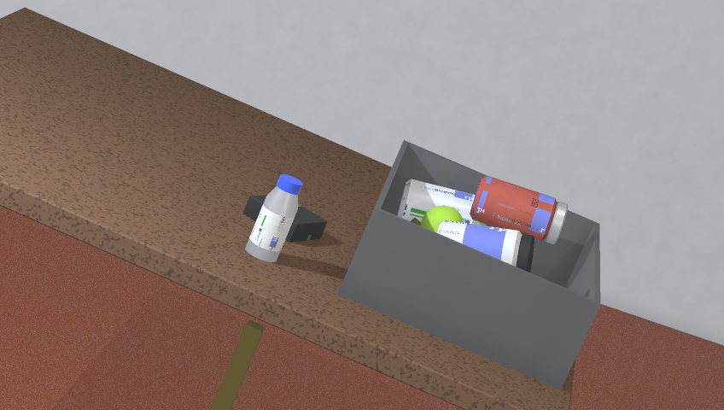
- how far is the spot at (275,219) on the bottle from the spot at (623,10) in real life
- 3.87 meters
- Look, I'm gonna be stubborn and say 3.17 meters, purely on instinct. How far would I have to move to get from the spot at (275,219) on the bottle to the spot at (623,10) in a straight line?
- 3.87 meters
